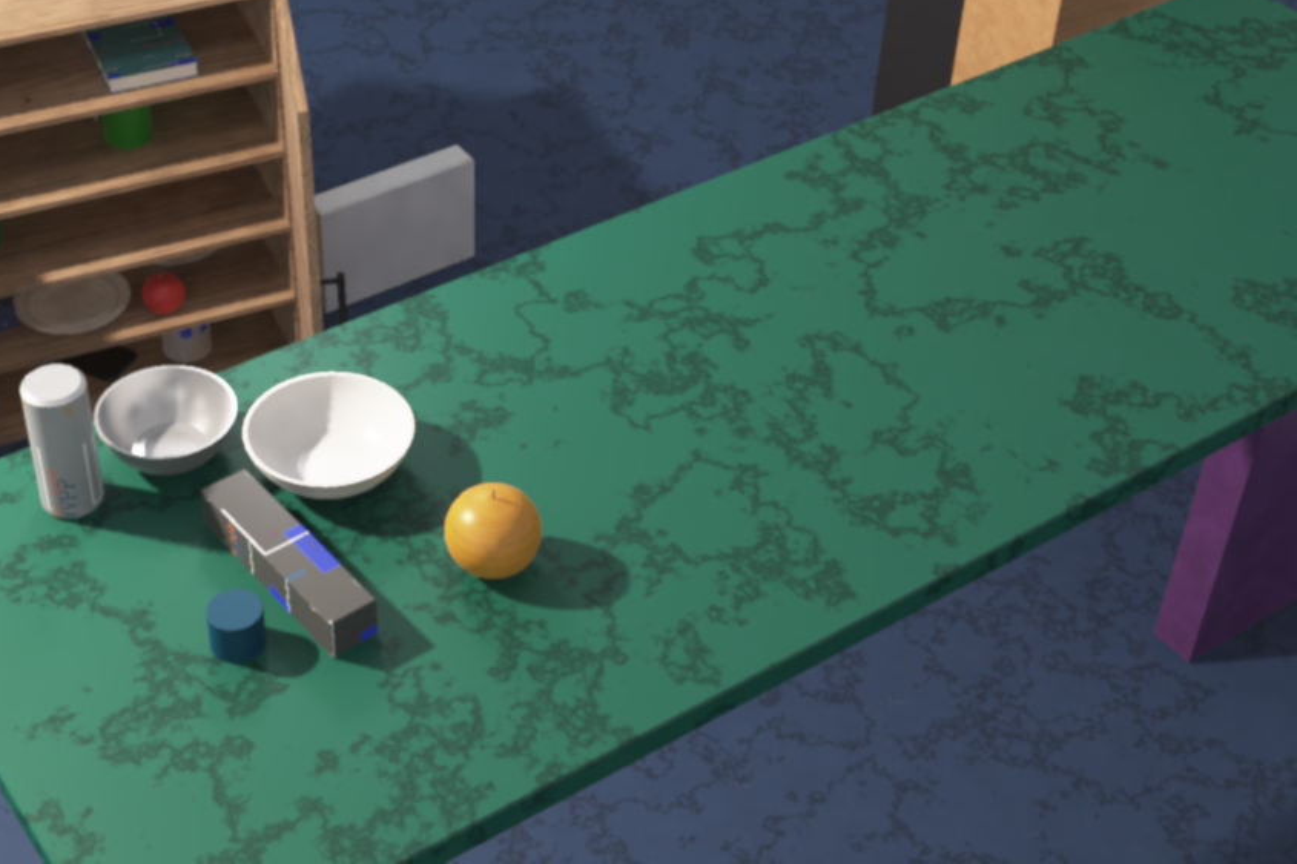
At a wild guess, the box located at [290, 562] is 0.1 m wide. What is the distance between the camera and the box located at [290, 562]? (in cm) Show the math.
Real span ~ 5.5 cm
Edge pixels: (265, 584), (314, 538)
Span in the image = sqrt((314 - 265)**2 + (584 - 538)**2) = 67 px
Focal length ~ 2120 px
Depth = focal length * real span / span in the image = 2120 * 5.5 / 67 = 174.0 cm
